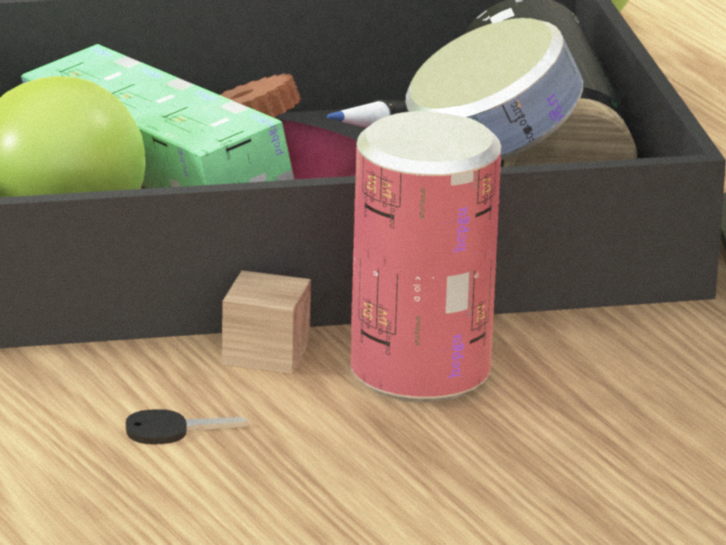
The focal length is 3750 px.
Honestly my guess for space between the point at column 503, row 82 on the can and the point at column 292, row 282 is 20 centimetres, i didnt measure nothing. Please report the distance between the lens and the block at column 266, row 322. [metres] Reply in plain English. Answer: The camera depth at the block at column 266, row 322 is 1.76 m.
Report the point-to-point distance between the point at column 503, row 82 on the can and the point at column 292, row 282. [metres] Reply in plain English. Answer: The distance from the point at column 503, row 82 on the can to the point at column 292, row 282 is 0.15 m.
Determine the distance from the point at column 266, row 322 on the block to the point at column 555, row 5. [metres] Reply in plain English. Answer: The Euclidean distance from the point at column 266, row 322 on the block to the point at column 555, row 5 measures 0.31 m.
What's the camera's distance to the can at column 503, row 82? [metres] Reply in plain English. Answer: The range from the camera to the can at column 503, row 82 is 1.84 m.
